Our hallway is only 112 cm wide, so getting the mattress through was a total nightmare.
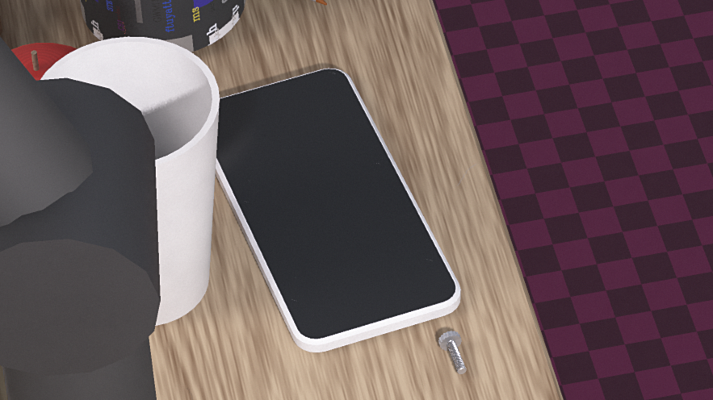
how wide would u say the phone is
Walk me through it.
Distance from the camera ≈ 142.0 cm
Edge pixels: (249, 245), (401, 174)
Size in the image = √((401 - 249)² + (245 - 174)²) = 168 px
Focal length ≈ 3210 px
Real size = distance from the camera × size in the image / focal length = 142.0 × 168 / 3210 = 7.4 cm
